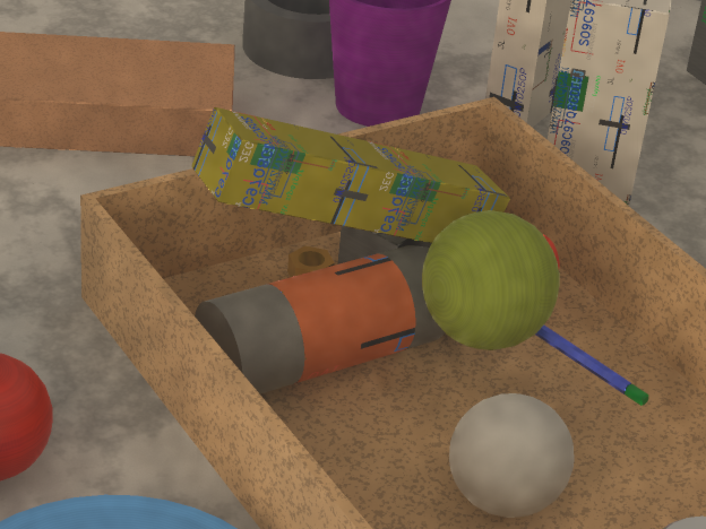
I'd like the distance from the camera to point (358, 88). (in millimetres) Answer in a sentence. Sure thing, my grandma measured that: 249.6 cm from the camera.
You said it's 2496 millimeters.

